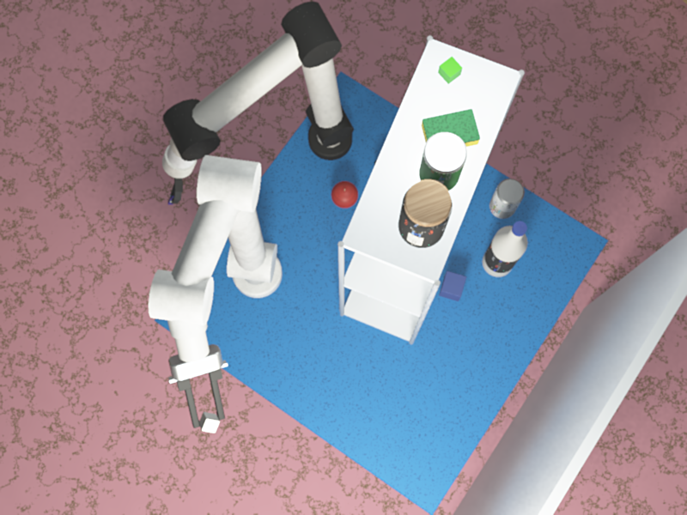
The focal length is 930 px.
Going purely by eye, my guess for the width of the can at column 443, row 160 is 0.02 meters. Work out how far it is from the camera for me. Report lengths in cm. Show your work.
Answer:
True size ≈ 7.2 cm
Opposite edges: (423, 152), (463, 167)
Size in pixels = √((463 − 423)² + (167 − 152)²) = 43 px
Distance = focal length × true size ÷ size in pixels = 930 × 7.2 ÷ 43 = 155.7 cm
